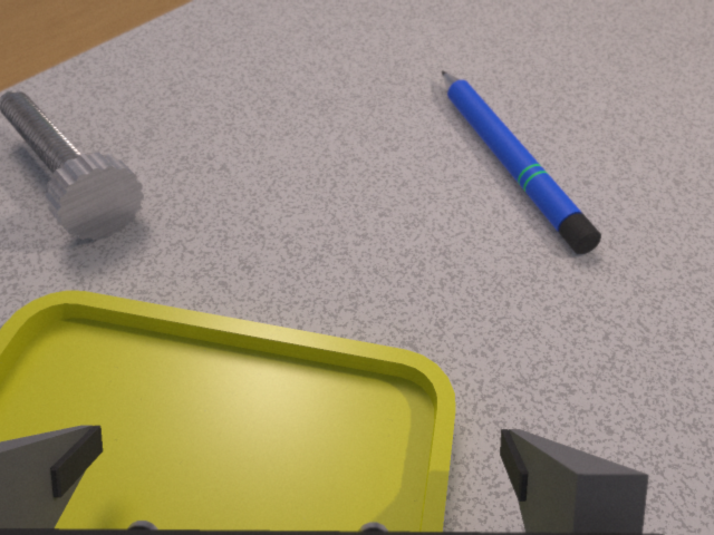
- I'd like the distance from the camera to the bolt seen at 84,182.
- about 194 mm
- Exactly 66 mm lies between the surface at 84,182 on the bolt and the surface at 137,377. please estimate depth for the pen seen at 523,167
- about 228 mm
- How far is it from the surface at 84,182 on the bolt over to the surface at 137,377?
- 66 mm
